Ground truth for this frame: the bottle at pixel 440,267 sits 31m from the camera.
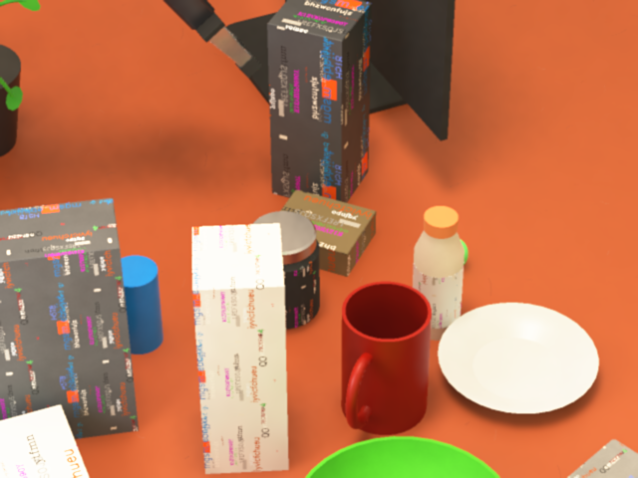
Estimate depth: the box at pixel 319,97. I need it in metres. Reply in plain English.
Roughly 1.61m.
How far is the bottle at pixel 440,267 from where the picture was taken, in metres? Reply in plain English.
31m can't be right. It looks like about 1.49m.
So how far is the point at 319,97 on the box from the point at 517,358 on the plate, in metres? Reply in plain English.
Just about 0.31m.
